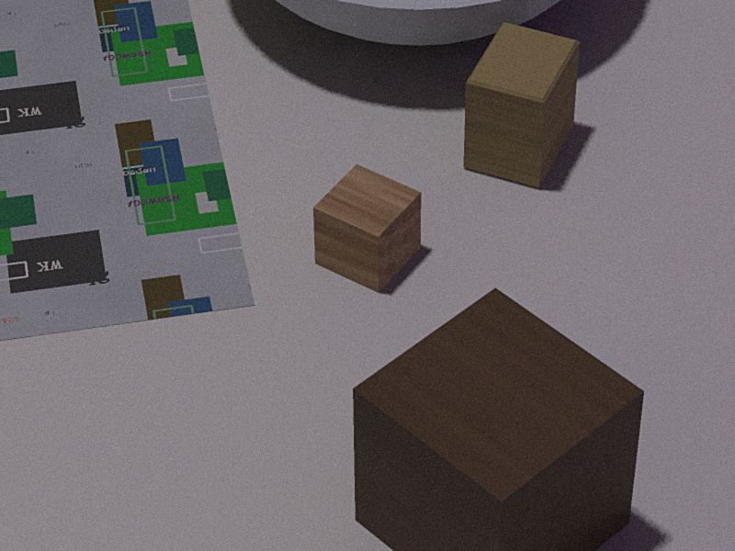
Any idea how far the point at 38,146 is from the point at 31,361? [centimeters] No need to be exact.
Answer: 10 cm
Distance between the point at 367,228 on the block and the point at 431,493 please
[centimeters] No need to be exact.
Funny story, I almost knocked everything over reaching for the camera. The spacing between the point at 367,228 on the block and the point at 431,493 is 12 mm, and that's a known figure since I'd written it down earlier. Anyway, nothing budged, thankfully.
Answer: I think there's been a mix-up: it looks like 12 cm, not 12 mm.
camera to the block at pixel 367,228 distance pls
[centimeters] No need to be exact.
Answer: 73 cm
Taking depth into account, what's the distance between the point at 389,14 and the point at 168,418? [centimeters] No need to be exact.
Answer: 17 cm
